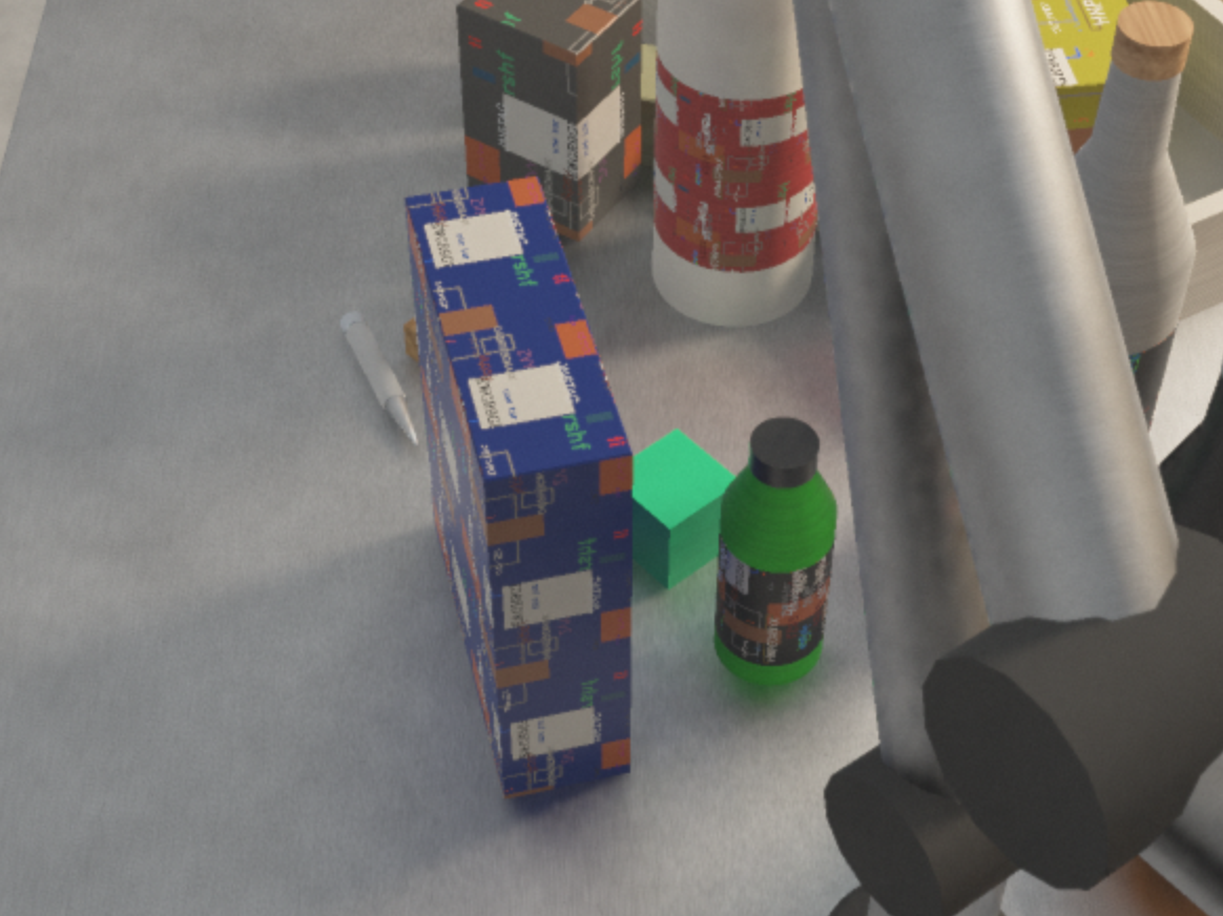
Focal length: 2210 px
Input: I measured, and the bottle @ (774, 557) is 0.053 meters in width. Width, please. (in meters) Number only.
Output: 0.053
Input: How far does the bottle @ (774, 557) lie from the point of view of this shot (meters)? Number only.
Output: 1.043
